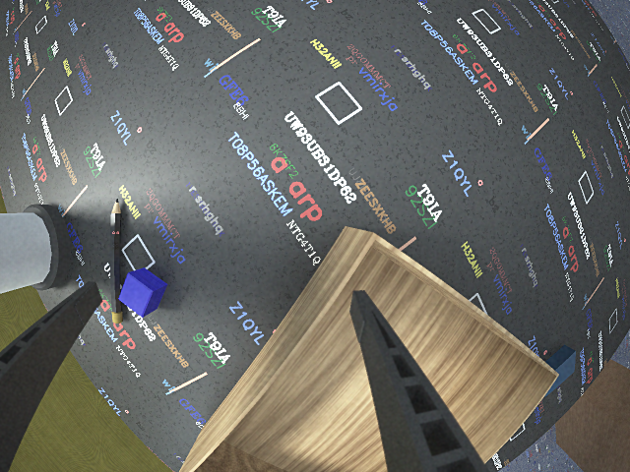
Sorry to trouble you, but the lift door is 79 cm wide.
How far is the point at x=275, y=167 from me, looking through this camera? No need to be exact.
~20 cm
